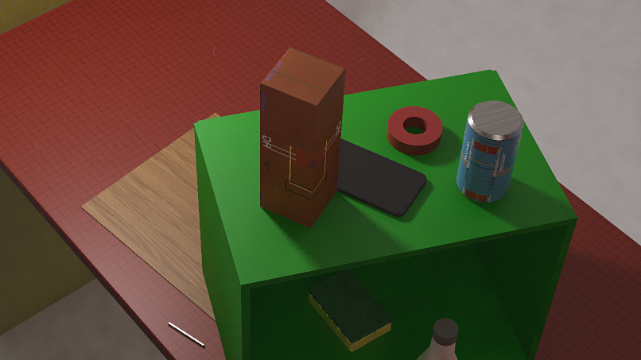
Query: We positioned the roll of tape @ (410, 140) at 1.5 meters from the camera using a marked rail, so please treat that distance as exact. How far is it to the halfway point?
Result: 0.75 meters
